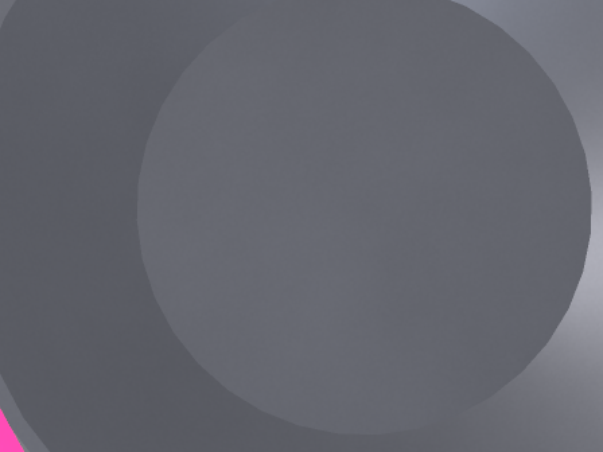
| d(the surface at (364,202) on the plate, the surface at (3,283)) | 7.2 cm. |
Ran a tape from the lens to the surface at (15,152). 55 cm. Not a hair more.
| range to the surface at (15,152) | 55 cm. |
